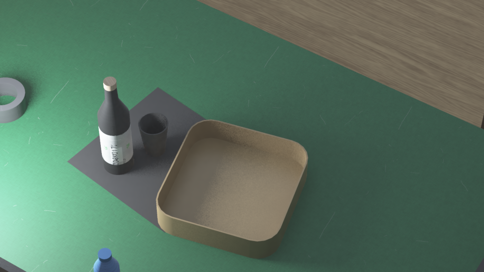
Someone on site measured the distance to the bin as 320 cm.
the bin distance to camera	320 cm
